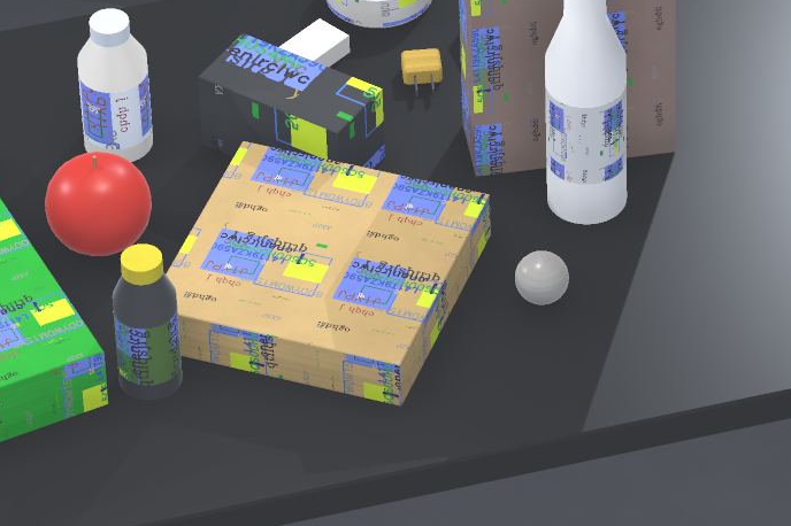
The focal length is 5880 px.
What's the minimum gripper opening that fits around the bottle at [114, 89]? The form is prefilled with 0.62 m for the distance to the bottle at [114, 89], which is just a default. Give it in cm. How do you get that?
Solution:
Distance from the camera ≈ 443.2 cm
Endpoints: (79, 88), (148, 82)
Span in the image = √((148 − 79)² + (88 − 82)²) = 69 px
True span = distance from the camera × span in the image / focal length = 443.2 × 69 / 5880 = 5.2 cm
